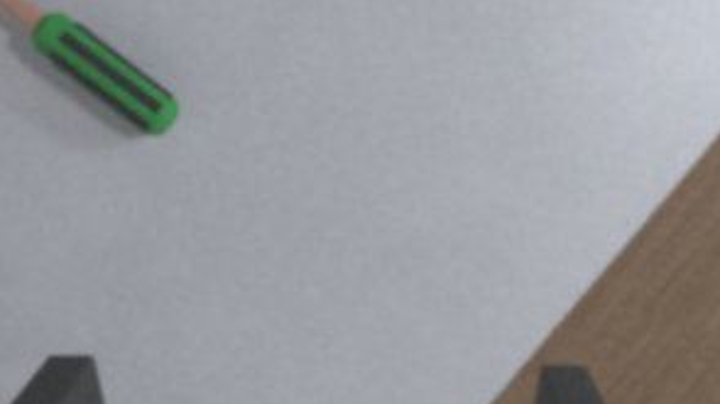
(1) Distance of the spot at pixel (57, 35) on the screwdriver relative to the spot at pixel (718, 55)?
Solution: 27.2 centimetres
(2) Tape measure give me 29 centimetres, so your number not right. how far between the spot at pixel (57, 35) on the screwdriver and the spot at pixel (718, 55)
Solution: 29 centimetres
